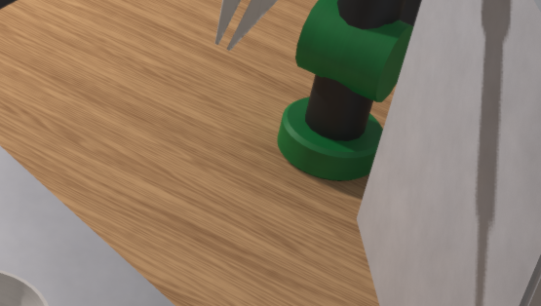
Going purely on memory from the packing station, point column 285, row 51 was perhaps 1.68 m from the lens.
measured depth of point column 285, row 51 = 1.34 m
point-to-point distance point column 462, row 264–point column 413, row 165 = 0.14 m
